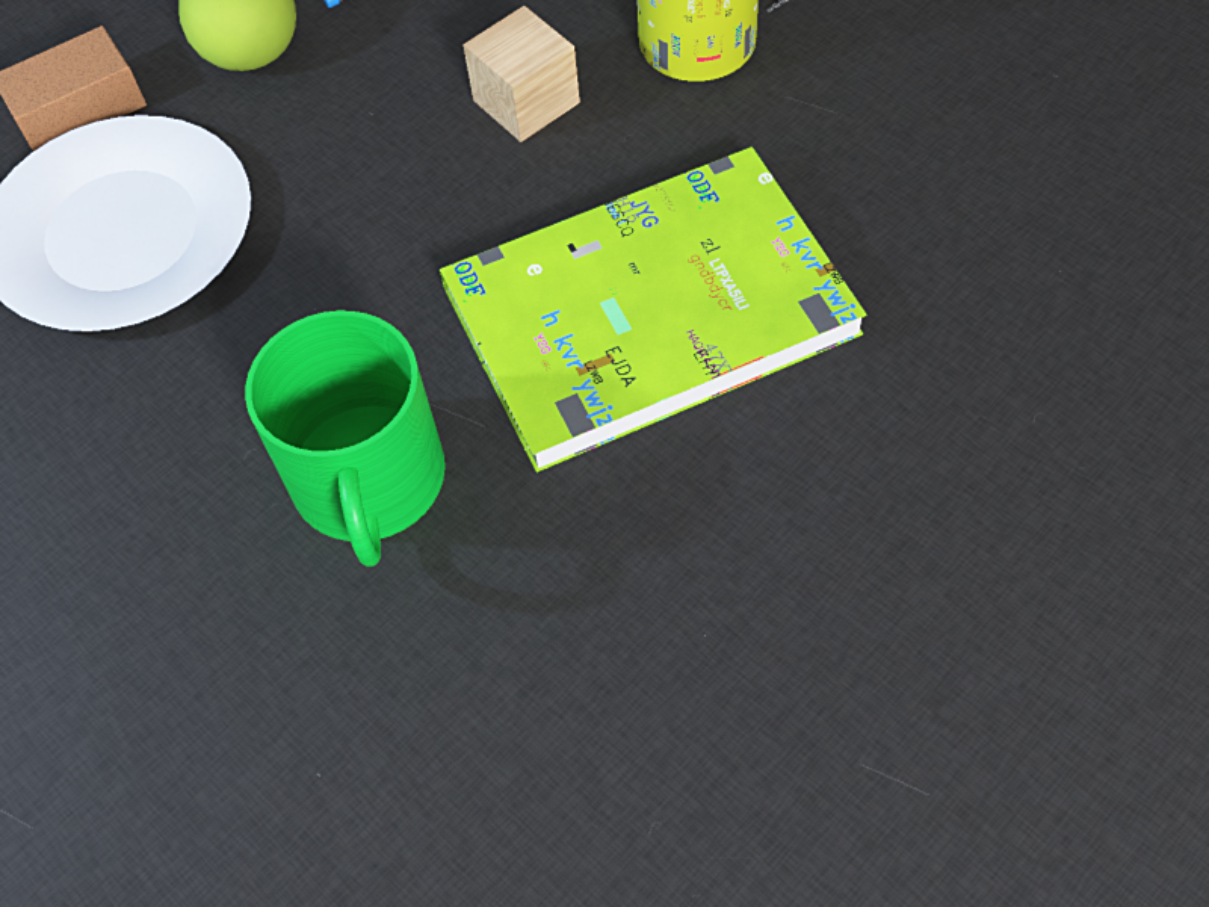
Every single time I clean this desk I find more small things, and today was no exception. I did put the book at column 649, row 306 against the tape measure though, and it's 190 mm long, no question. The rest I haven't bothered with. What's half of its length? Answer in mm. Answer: 95 mm.
